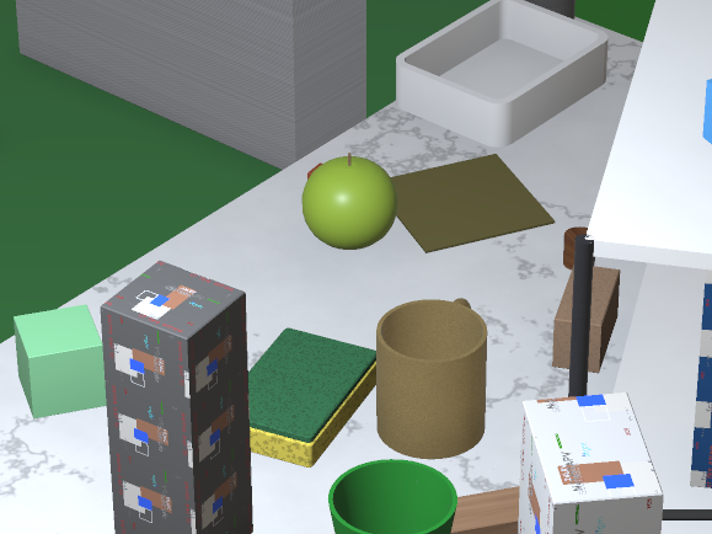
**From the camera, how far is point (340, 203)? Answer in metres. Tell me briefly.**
Point (340, 203) sits 2.22 m from the camera.

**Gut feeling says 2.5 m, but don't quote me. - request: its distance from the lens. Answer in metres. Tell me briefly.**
Point (340, 203) sits 2.22 m from the camera.

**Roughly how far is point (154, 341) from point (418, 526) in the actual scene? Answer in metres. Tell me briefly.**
Measured in 3D, the distance from point (154, 341) to point (418, 526) is 0.22 m.

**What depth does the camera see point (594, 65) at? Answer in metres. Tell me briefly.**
Seen from the camera, point (594, 65) lies at a depth of 2.44 m.

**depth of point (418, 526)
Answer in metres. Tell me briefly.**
Measured from the camera, point (418, 526) is 1.92 m away.

